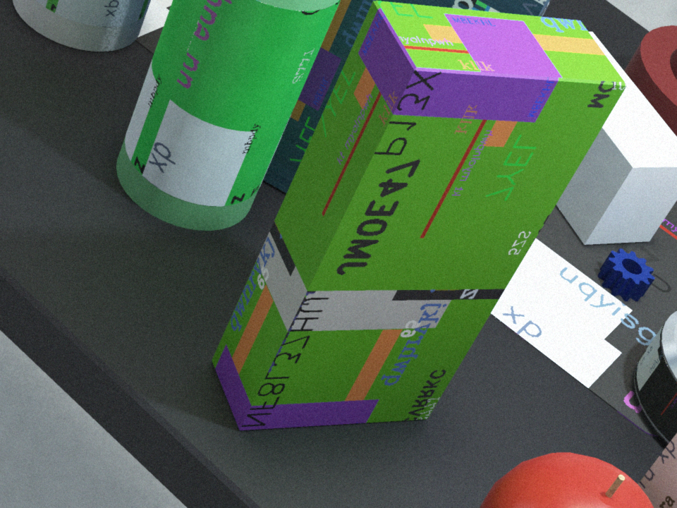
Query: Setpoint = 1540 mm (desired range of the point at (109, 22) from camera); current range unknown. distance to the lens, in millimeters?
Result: Estimated at 743 mm.
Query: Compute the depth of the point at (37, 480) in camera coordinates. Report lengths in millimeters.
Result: The depth is 1616 mm.
